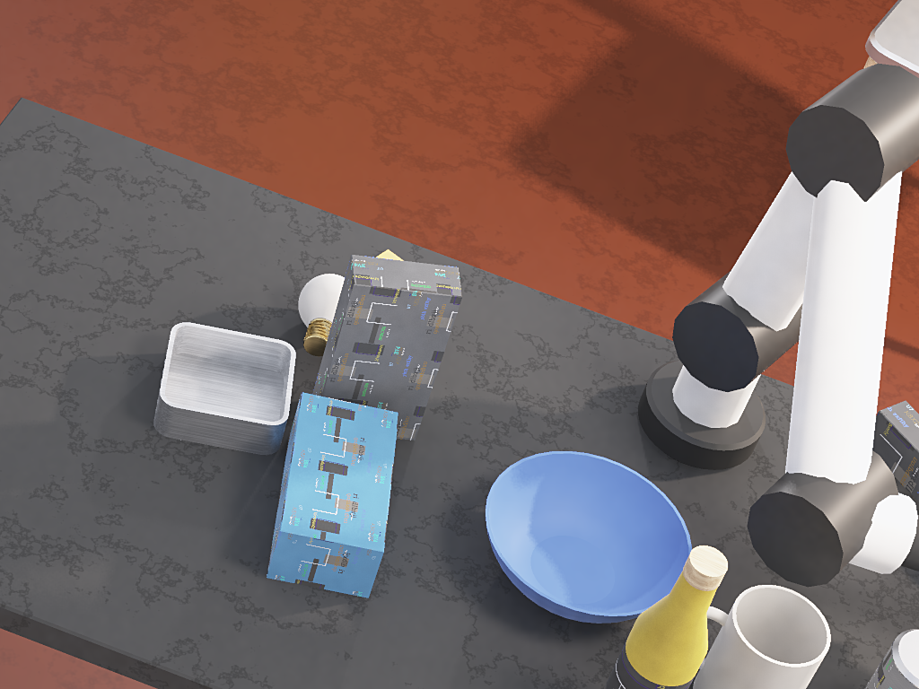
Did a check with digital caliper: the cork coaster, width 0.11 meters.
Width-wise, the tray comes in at 0.12 meters.
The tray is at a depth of 1.92 meters.
